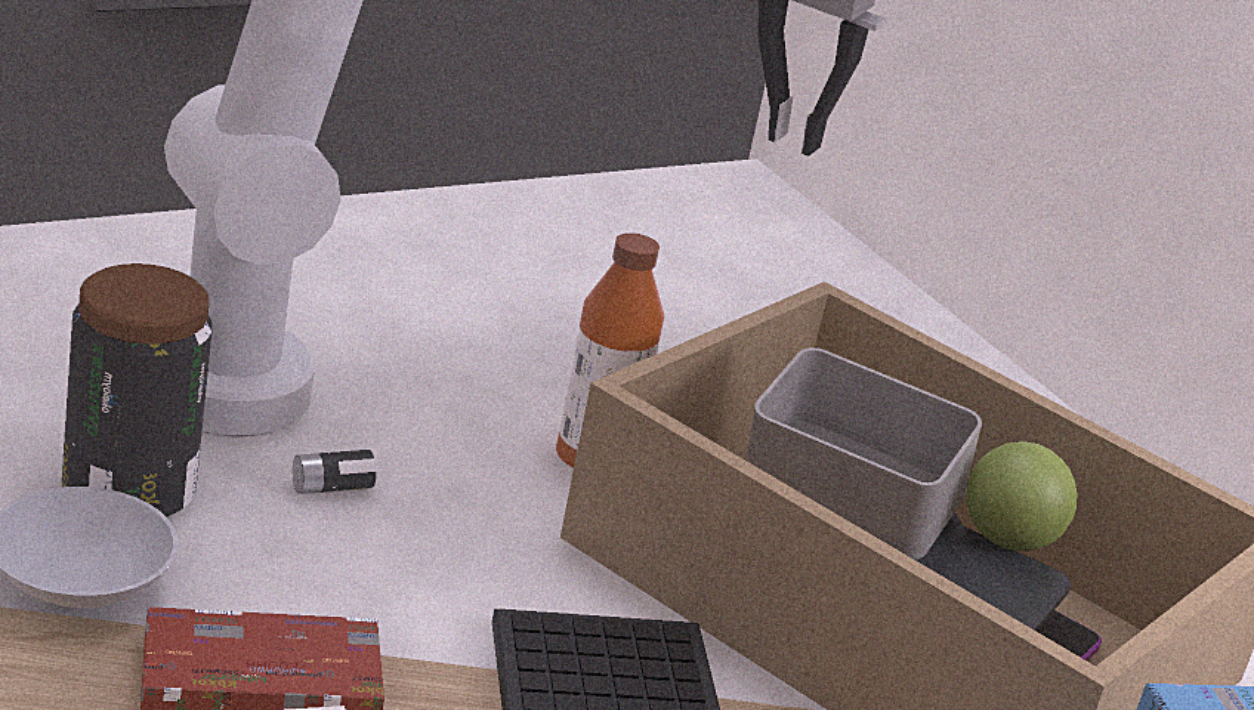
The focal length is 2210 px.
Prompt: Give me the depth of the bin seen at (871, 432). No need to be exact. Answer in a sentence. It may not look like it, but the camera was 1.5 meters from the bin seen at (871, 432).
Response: The answer is 1.5 meters.

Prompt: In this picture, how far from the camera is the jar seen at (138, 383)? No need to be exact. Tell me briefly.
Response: 1.4 meters.

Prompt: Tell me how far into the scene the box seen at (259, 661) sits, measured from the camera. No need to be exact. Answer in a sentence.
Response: That's 1.3 meters.

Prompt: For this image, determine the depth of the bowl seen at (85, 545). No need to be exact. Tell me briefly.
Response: 1.4 meters from the camera.

